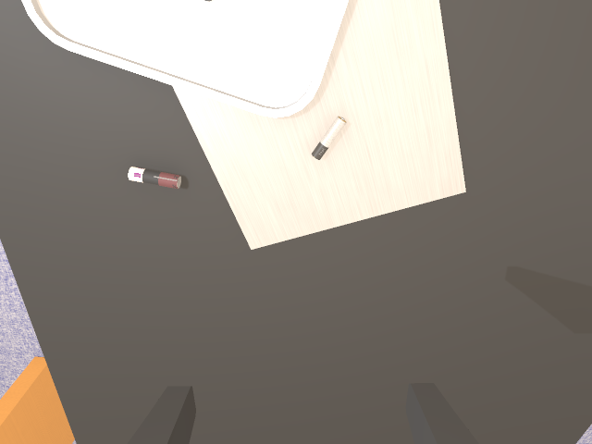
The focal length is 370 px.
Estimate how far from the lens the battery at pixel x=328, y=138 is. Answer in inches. About 13.9 in from the camera.
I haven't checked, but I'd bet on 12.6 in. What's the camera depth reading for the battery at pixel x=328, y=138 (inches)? That's 13.9 in.
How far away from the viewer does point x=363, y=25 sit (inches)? 12.4 in, roughly.
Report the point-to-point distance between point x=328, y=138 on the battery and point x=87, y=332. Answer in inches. It comes to 16.8 in.
